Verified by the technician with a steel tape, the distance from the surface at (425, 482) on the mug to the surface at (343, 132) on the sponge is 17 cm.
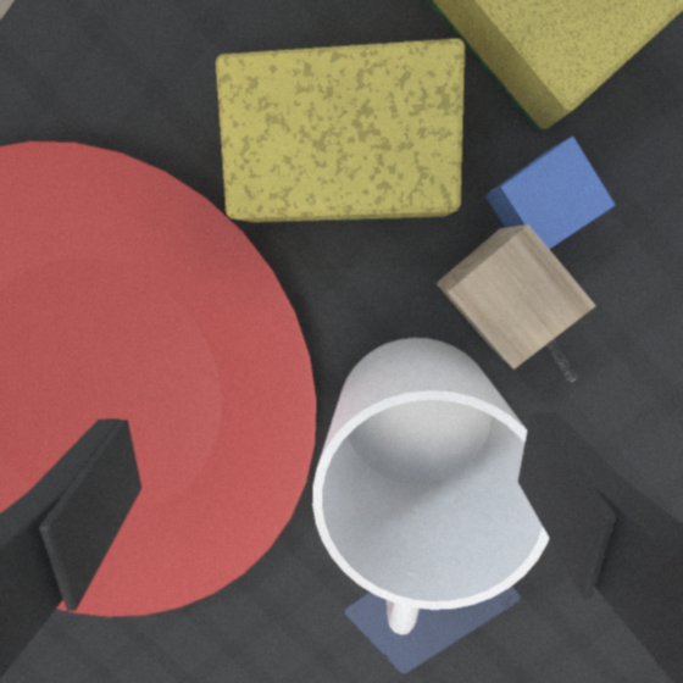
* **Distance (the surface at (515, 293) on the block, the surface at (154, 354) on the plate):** 17.6 cm
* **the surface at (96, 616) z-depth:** 28.3 cm
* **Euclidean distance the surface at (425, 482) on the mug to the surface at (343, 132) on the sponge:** 17 cm
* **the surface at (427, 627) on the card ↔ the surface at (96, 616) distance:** 19.7 cm
